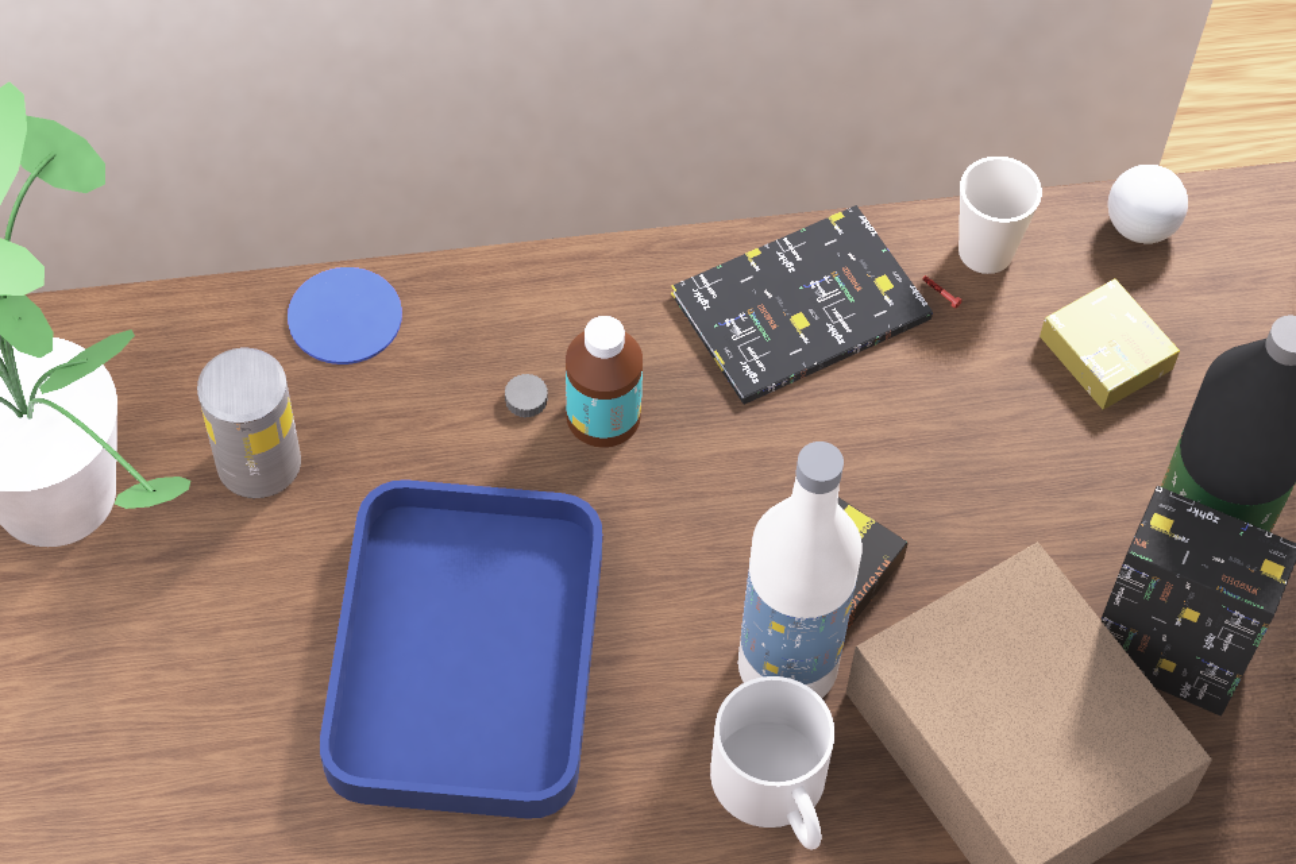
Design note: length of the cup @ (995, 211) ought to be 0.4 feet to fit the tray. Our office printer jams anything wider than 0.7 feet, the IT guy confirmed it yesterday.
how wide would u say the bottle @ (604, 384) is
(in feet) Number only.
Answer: 0.2
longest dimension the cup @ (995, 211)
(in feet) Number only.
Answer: 0.3
